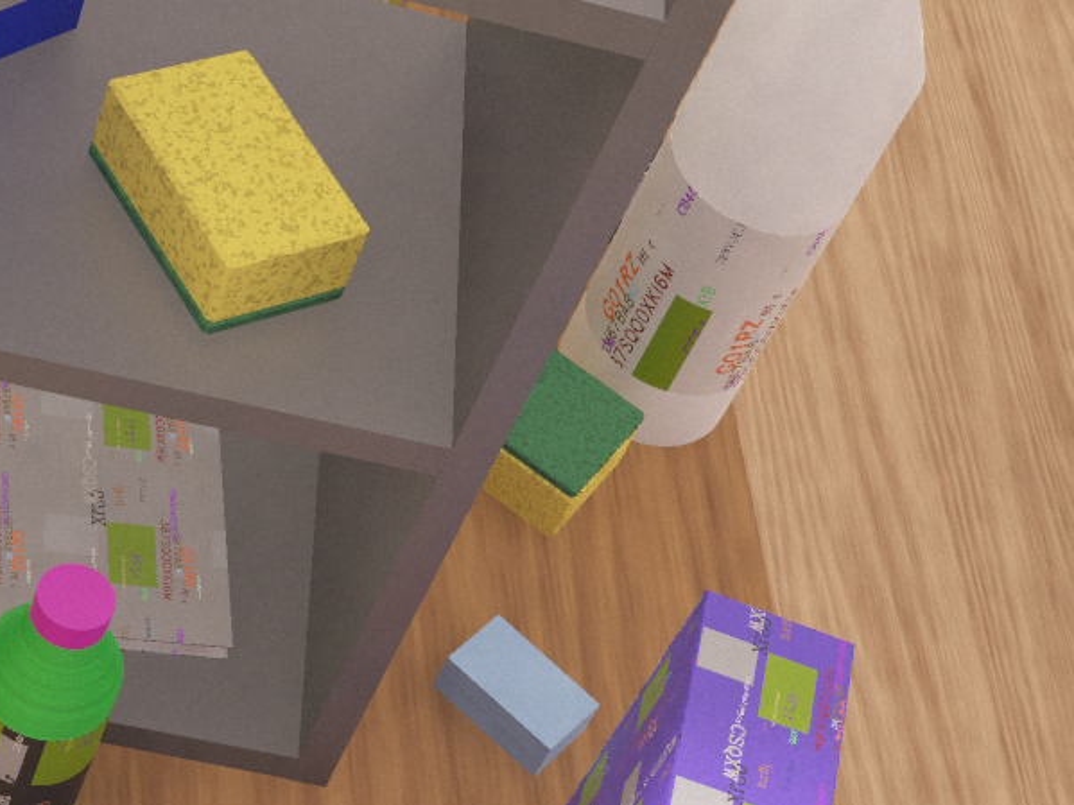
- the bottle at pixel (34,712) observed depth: 108 cm
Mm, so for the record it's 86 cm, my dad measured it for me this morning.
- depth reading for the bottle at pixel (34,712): 86 cm
